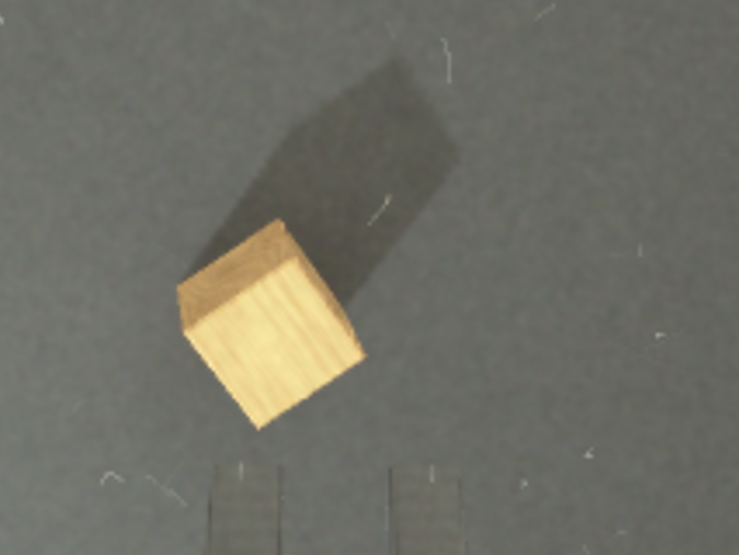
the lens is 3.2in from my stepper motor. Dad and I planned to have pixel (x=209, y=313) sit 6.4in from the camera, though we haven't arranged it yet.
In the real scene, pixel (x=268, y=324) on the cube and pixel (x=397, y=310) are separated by 1.5in, point to point.
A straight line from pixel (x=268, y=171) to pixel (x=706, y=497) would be 5in long.
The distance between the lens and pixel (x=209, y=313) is 7.7in.
